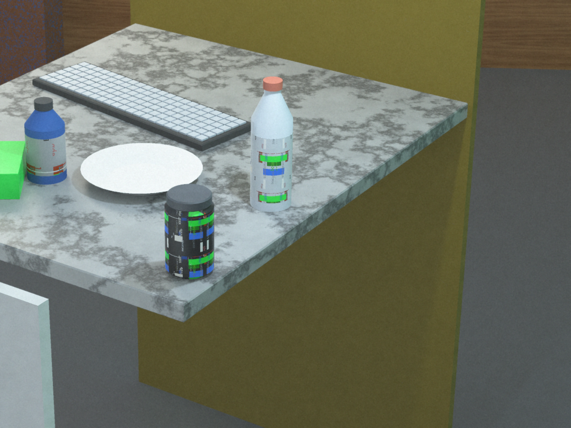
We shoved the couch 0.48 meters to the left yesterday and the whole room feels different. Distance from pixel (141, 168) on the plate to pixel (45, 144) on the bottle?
around 0.17 meters
